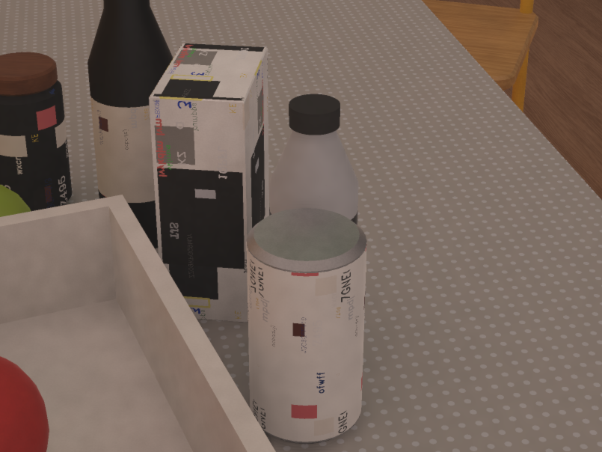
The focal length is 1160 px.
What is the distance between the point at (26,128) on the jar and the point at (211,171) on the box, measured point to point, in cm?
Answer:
20.4
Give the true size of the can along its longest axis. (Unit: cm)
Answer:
13.3
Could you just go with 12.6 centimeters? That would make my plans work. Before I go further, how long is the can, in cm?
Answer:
13.3
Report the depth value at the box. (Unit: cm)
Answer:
72.3
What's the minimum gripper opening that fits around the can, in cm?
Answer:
6.4
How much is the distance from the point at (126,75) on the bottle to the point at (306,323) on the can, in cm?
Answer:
25.7
